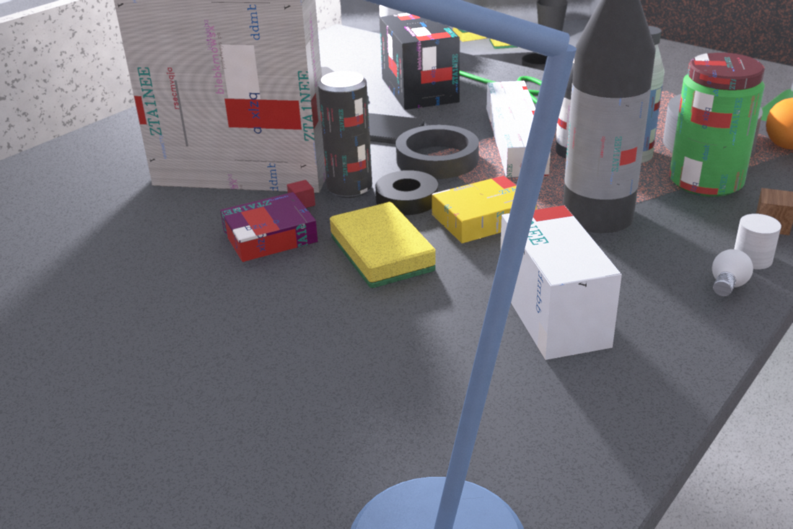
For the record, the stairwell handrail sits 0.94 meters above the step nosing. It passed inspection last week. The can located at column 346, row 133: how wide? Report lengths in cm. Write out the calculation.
Depth ≈ 96.6 cm
Endpoints: (322, 136), (369, 132)
Span in pixels = √((369 − 322)² + (136 − 132)²) = 47 px
Focal length ≈ 880 px
True span = depth × span in pixels ÷ focal length = 96.6 × 47 ÷ 880 = 5.2 cm
